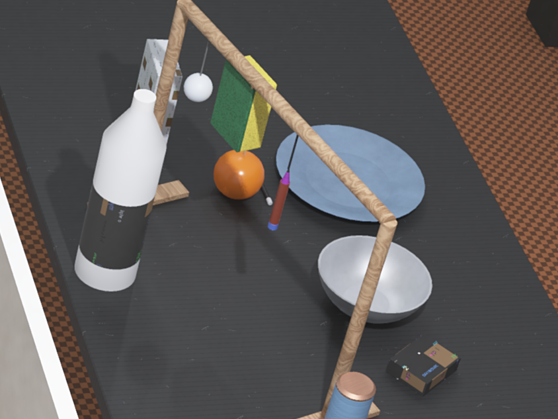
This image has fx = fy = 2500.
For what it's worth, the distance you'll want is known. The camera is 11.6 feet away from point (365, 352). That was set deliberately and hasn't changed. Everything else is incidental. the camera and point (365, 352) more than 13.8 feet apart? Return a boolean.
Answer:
False
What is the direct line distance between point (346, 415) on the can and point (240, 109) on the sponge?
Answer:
1.5 feet.
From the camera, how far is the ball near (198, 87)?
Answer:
11.4 feet.
